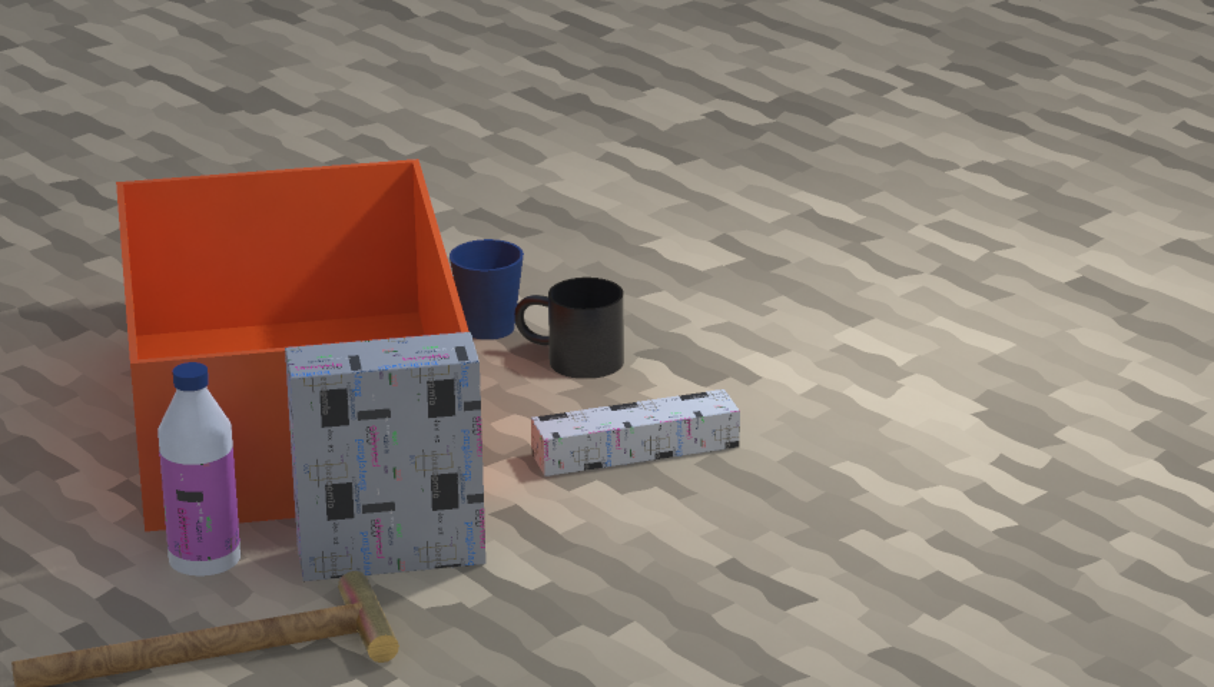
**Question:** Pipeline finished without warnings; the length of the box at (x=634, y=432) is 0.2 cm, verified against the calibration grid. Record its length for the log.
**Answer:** About 0.2 m, going by the photo. Is 0.2 cm a typo?

